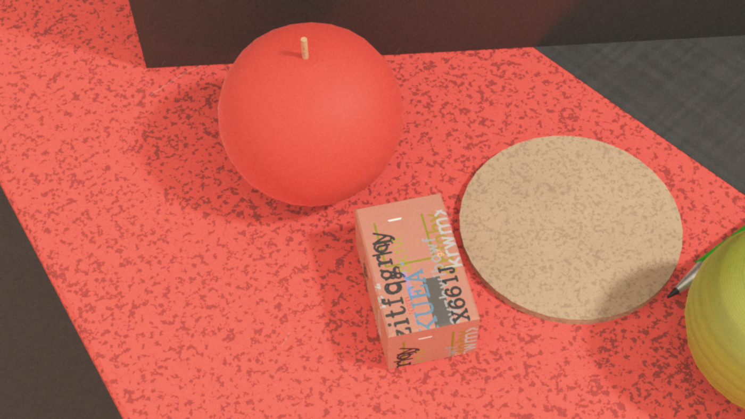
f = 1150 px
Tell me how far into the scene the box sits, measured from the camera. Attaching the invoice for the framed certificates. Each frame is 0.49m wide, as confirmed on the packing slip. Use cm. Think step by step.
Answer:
True size ≈ 3.9 cm
Endpoints: (368, 292), (463, 267)
Size in pixels = √((463 − 368)² + (292 − 267)²) = 98 px
Depth = focal length × true size ÷ size in pixels = 1150 × 3.9 ÷ 98 = 45.8 cm
